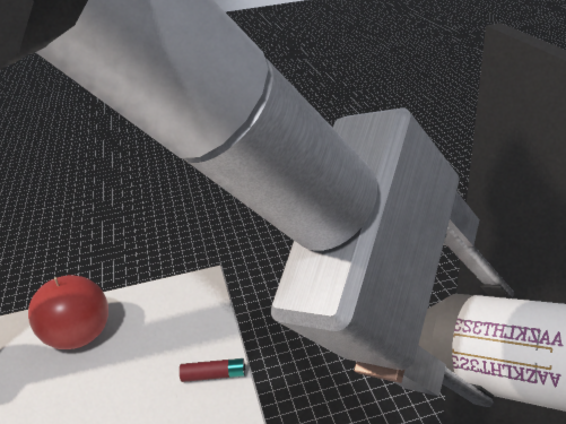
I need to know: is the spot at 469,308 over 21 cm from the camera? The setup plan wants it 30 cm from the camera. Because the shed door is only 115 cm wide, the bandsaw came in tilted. Yes
